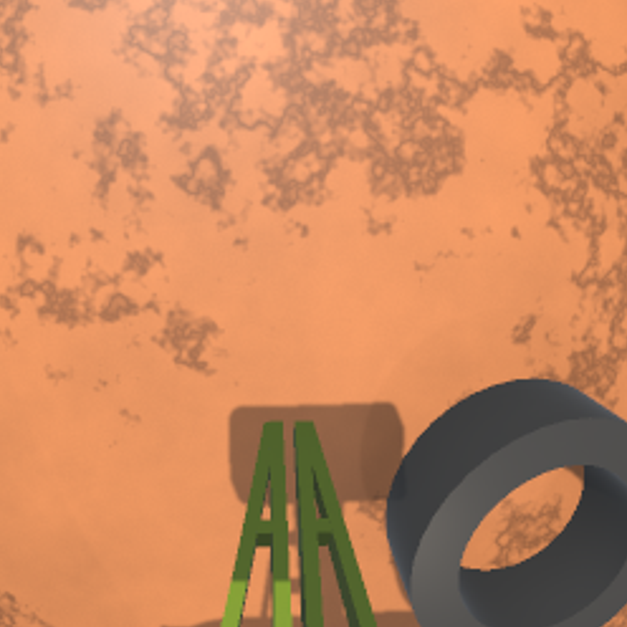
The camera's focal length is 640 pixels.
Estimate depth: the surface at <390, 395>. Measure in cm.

roughly 25 cm

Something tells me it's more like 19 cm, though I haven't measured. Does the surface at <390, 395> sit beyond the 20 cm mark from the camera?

yes

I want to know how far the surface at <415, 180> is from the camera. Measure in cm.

roughly 24 cm

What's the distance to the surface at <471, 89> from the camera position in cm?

roughly 23 cm

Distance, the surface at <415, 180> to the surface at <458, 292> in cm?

roughly 5 cm

